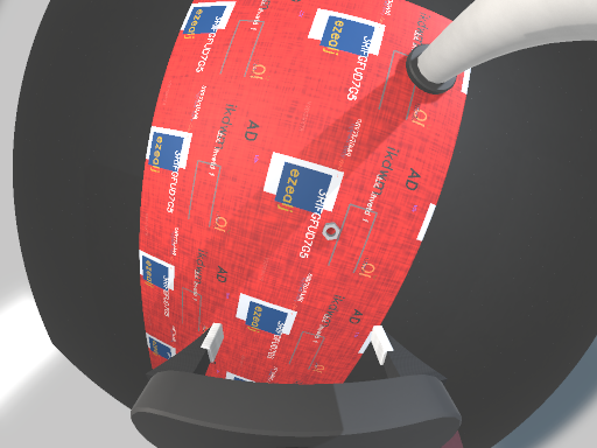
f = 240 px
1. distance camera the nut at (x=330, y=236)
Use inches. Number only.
16
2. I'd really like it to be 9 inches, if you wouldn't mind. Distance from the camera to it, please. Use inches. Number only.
16
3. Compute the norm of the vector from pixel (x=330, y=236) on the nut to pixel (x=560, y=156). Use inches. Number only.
77
